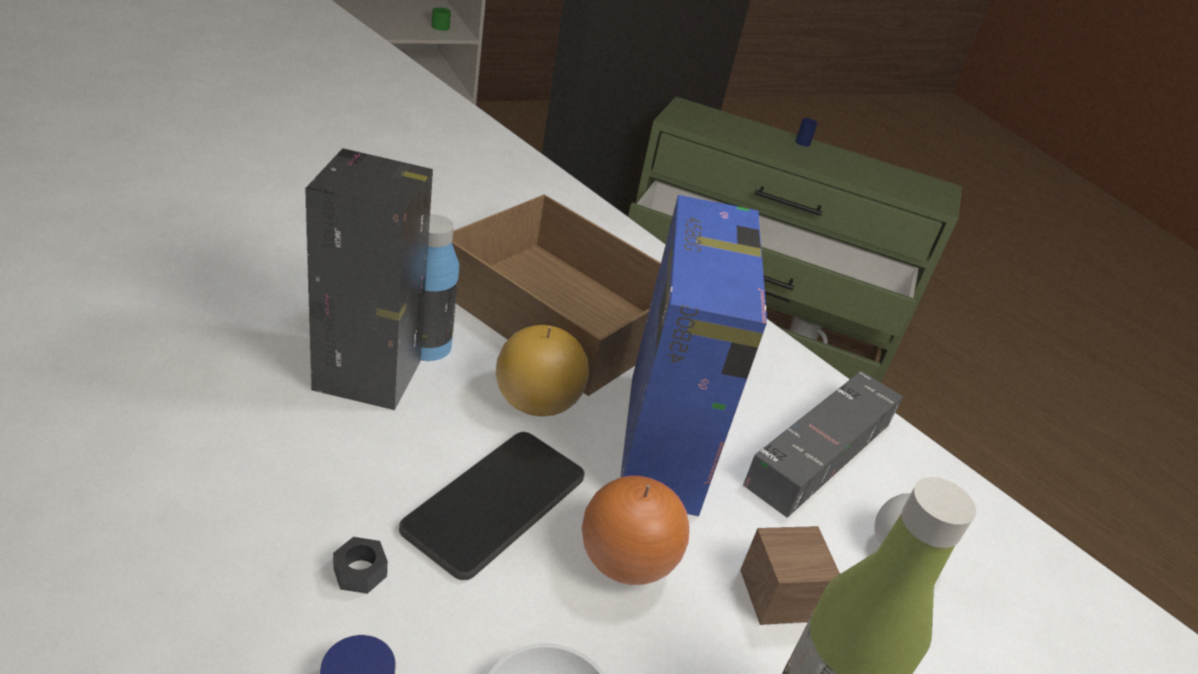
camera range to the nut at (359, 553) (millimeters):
625
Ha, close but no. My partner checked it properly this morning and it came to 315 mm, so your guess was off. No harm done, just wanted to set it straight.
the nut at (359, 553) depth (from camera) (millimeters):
315
